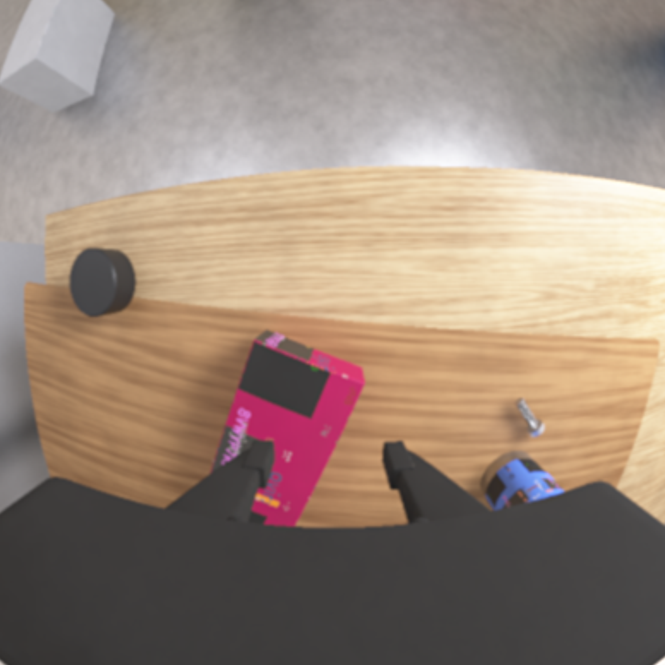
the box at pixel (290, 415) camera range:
21.7 cm
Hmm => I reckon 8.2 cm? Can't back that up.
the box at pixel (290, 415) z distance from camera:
21.7 cm
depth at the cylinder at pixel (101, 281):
21.3 cm
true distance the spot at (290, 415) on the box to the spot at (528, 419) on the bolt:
19.4 cm
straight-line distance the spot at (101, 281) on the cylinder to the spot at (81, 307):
3.3 cm
